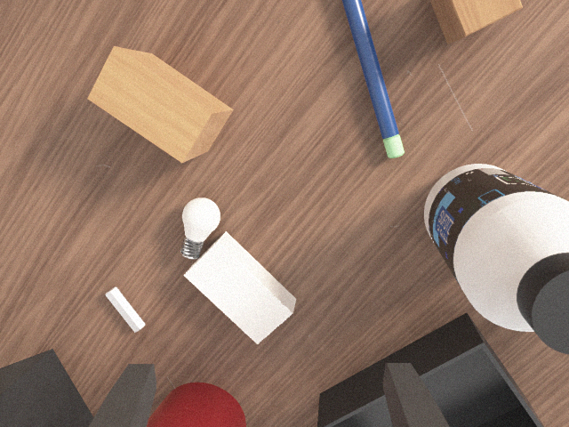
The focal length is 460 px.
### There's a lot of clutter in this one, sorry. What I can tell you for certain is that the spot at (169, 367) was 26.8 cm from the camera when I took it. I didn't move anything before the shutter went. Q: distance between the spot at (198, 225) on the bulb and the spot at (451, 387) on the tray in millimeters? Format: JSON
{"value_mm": 161}

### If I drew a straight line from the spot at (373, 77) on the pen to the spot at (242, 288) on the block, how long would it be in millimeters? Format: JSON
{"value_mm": 119}

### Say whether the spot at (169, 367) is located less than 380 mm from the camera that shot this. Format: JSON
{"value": true}

